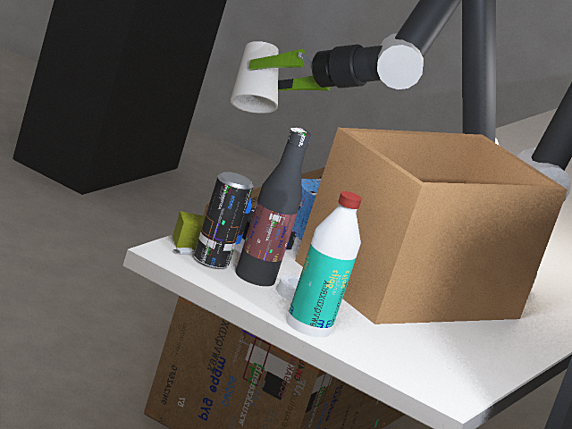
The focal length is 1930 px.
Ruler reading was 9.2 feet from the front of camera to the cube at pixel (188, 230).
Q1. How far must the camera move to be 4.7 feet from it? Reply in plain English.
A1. Going by the figure you gave, it's 4.5 feet.

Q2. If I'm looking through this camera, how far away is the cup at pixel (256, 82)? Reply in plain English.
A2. The camera is 10.4 feet from the cup at pixel (256, 82).

